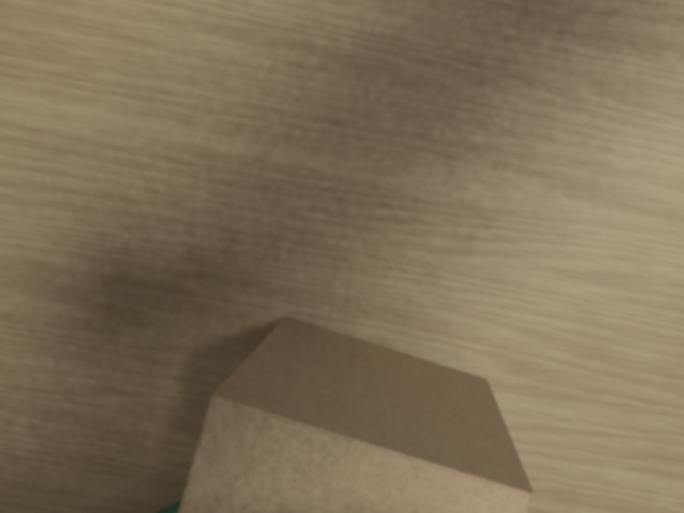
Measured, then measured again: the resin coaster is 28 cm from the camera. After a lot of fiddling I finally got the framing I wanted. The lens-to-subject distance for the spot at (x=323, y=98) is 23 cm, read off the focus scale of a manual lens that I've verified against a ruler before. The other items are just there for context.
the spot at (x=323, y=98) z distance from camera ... 23 cm
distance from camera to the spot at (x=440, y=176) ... 23 cm
